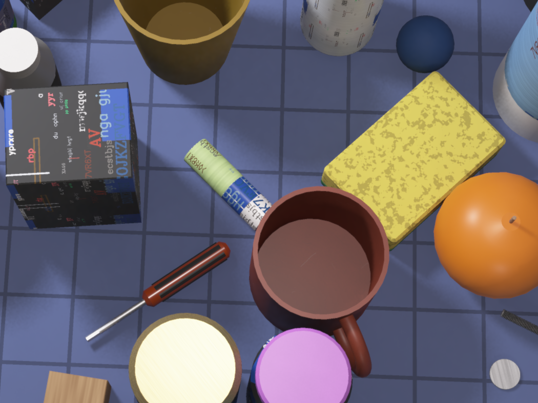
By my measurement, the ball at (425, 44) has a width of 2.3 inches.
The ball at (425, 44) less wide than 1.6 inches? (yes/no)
No

